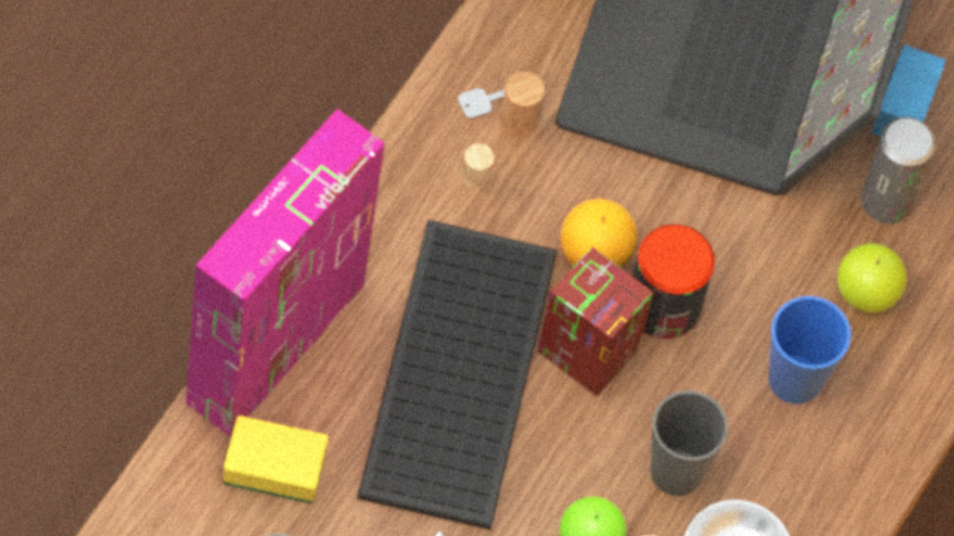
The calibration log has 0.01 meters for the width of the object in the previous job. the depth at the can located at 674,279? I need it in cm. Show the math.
Actual size ≈ 7.1 cm
Endpoints: (634, 271), (706, 291)
Apparent size = √((706 − 634)² + (291 − 271)²) = 75 px
Focal length ≈ 4840 px
Distance = focal length × actual size / apparent size = 4840 × 7.1 / 75 = 458.2 cm
